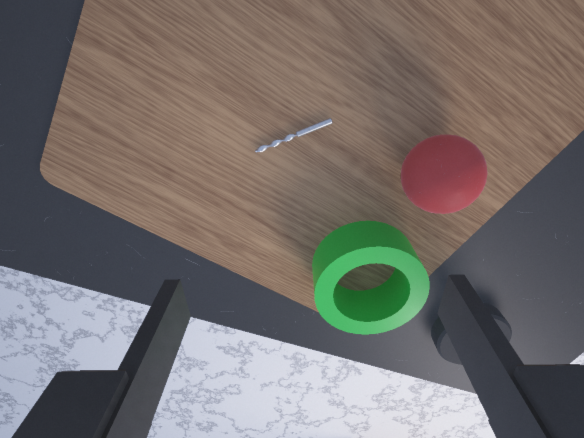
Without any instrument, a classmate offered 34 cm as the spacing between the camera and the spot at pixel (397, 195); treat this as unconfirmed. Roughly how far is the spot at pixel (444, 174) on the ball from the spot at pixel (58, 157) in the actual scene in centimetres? Close to 34 cm.
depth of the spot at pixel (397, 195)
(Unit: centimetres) 31 cm or so.
